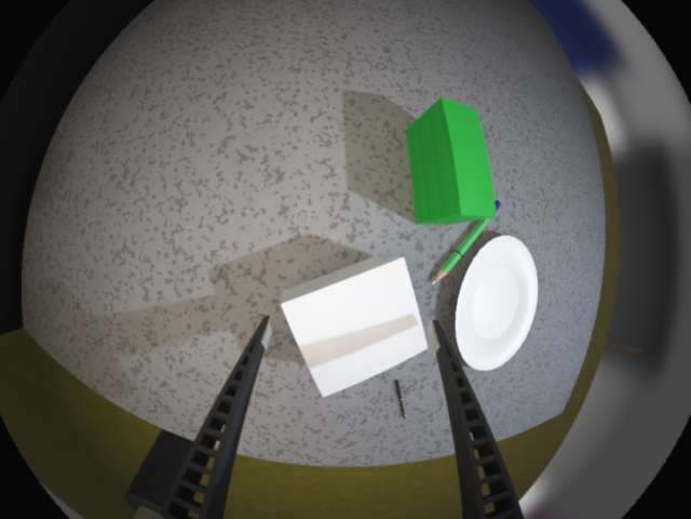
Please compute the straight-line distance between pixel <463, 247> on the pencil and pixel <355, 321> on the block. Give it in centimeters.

12.5 cm

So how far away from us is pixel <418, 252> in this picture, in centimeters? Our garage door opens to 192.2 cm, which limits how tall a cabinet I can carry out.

18.7 cm

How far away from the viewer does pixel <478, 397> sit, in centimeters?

21.5 cm

